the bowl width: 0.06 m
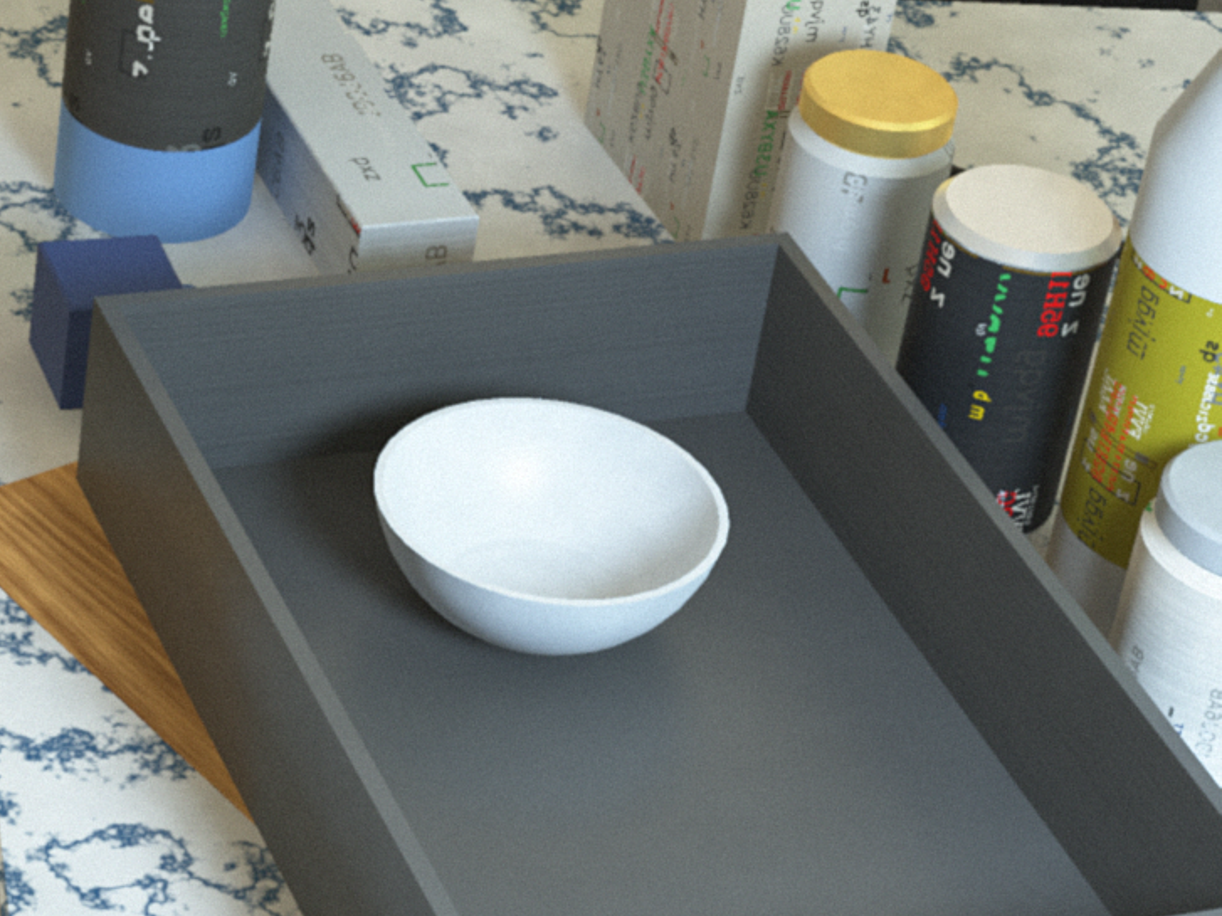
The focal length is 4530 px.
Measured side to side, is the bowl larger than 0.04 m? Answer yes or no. yes
